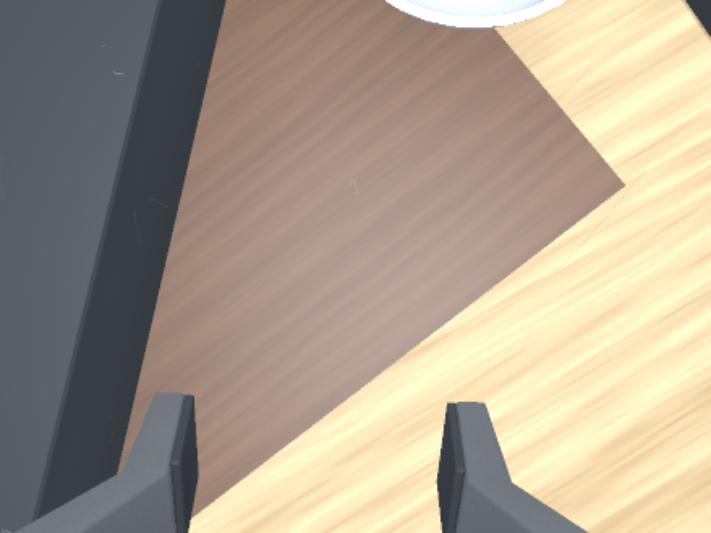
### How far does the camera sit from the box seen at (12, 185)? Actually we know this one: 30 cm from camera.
30 cm

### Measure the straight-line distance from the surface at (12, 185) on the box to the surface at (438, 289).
Around 16.3 cm

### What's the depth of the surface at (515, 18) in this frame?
Around 34.5 cm

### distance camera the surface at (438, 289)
Around 36.9 cm

